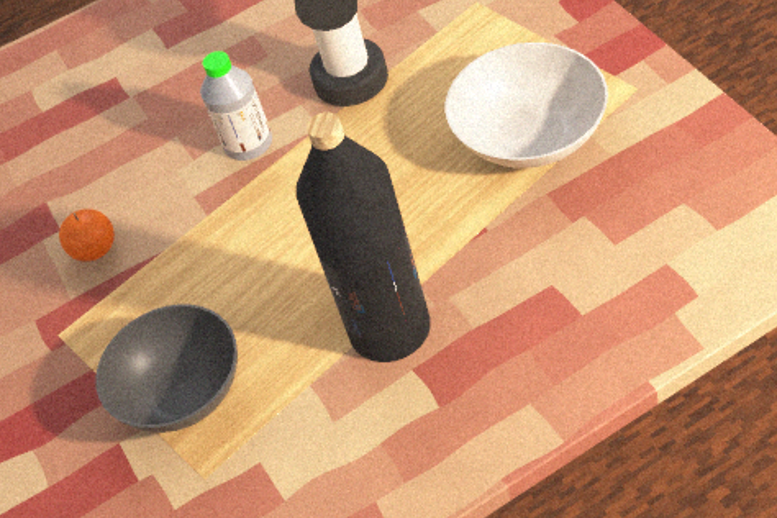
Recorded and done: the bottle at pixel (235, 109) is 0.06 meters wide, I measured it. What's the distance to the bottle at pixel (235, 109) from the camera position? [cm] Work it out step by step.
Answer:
Actual size = 6.0 cm (your figure)
Opposite edges: (210, 114), (256, 96)
Size in the image = √((256 − 210)² + (114 − 96)²) = 49 px
Focal length ≈ 1260 px
Depth = focal length × actual size ÷ size in the image = 1260 × 6.0 ÷ 49 = 154.3 cm
